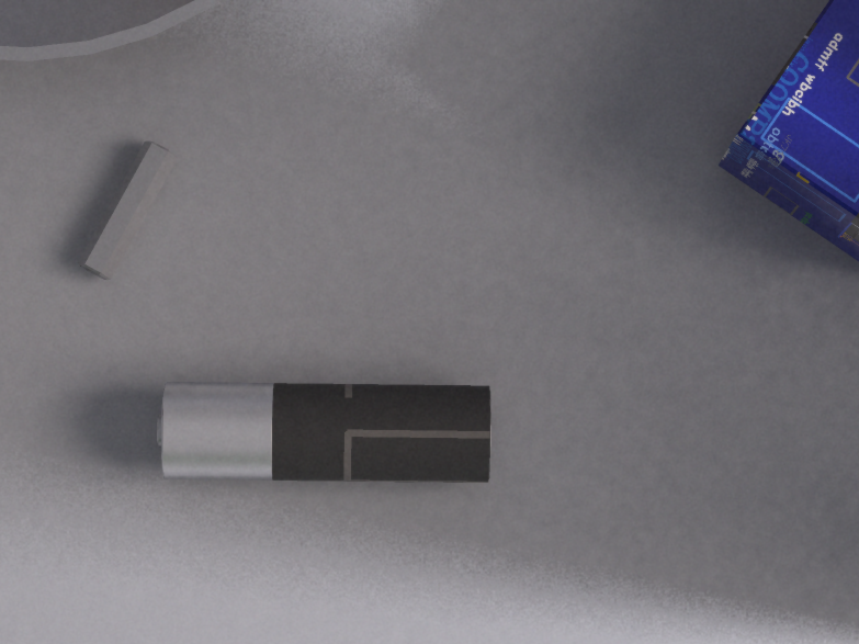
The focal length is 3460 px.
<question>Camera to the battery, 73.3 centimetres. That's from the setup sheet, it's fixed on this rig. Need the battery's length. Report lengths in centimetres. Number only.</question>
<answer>7.1</answer>
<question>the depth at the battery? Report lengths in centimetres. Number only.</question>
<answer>73.3</answer>
